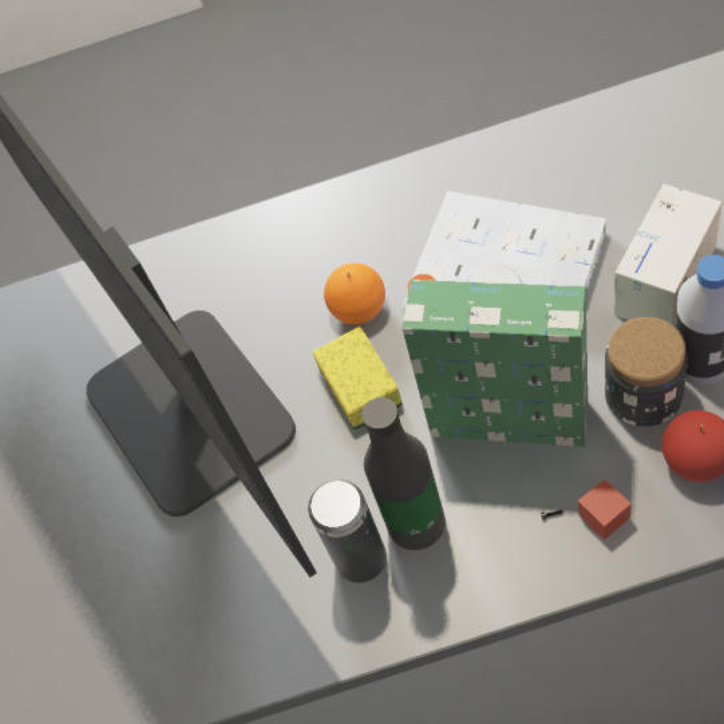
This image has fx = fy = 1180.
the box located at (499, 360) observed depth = 107.7 centimetres.
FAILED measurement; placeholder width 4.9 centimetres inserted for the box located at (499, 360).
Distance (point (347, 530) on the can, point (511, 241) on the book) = 42.4 centimetres.
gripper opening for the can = 5 centimetres.
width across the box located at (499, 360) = 16.2 centimetres.
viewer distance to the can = 105.4 centimetres.
